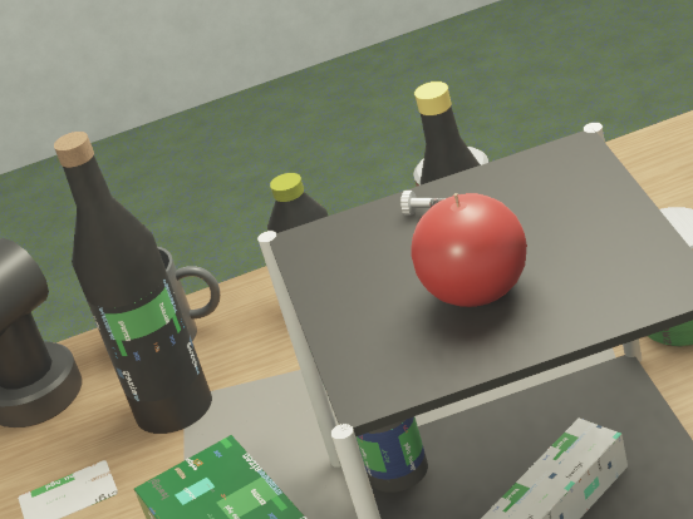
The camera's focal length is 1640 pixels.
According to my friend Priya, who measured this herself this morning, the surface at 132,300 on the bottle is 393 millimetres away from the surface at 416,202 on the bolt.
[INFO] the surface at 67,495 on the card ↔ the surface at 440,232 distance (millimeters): 683
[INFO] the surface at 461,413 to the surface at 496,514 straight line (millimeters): 230
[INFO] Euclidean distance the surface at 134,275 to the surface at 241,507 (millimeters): 304
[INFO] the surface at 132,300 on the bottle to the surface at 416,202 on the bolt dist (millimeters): 393
